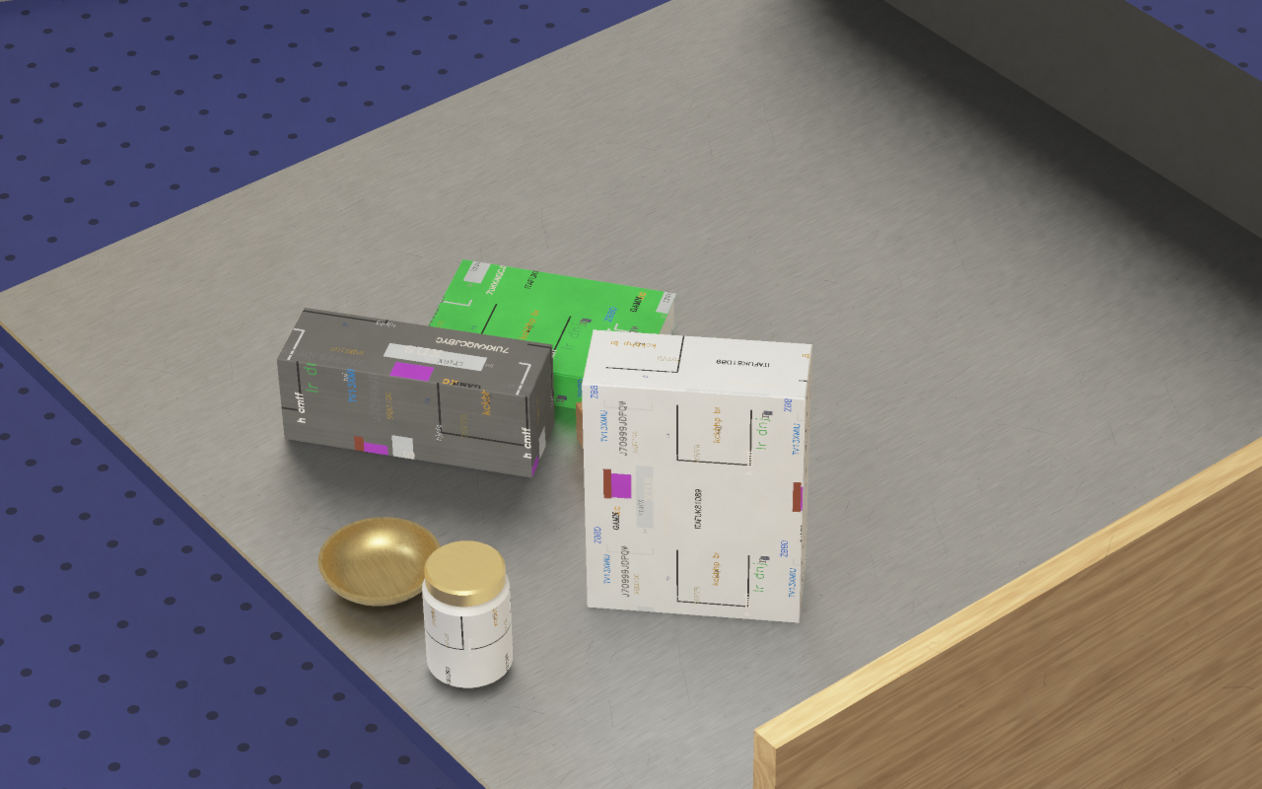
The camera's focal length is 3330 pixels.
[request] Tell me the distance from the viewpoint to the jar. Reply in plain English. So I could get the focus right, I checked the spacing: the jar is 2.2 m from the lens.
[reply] The distance from the camera to the jar is 2.2 m.
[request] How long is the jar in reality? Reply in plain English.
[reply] Along its longest axis, the jar measures 0.1 m.
